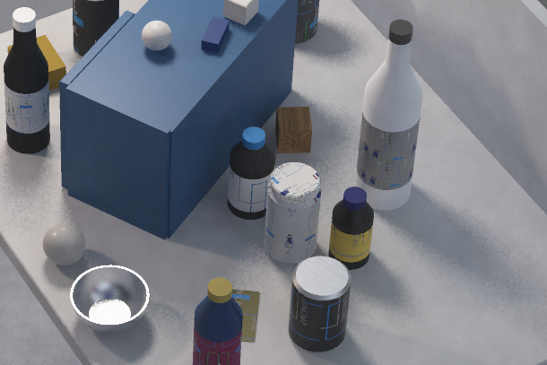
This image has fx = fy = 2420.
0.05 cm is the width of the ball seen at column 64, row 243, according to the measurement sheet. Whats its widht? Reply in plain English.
It looks closer to 0.05m, so I'd double-check that 0.05 cm.
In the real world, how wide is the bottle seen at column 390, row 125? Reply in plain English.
My estimate is 0.07m.
